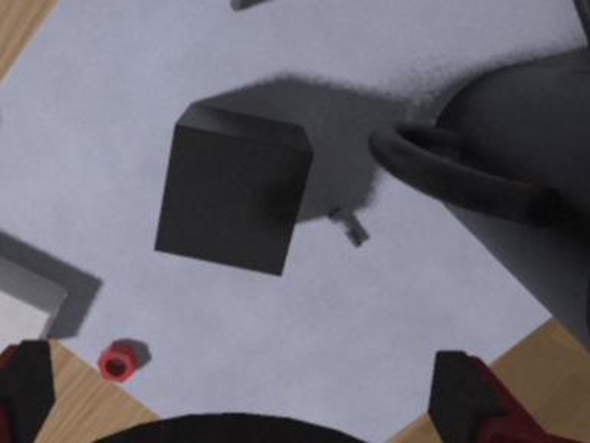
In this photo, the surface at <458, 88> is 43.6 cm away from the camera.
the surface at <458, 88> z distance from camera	43.6 cm
